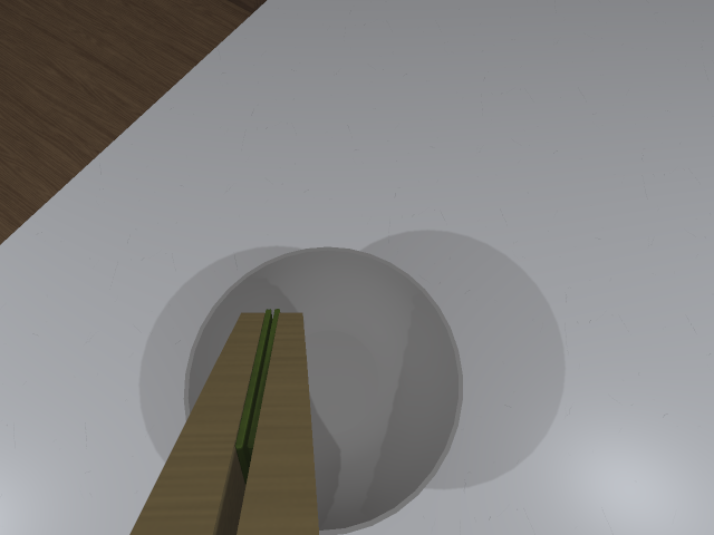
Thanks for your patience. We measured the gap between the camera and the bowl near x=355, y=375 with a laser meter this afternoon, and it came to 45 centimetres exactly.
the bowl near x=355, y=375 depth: 45 centimetres
